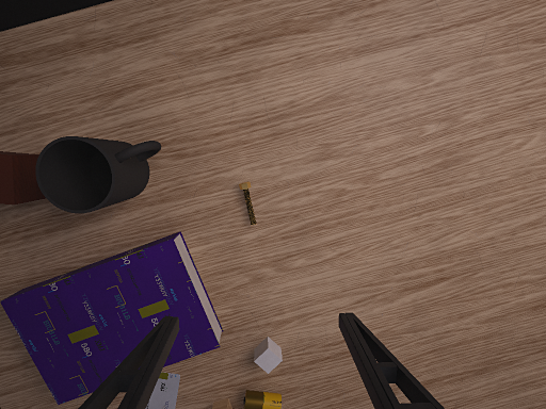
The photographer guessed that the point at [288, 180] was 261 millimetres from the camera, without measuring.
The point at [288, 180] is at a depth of 385 millimetres.
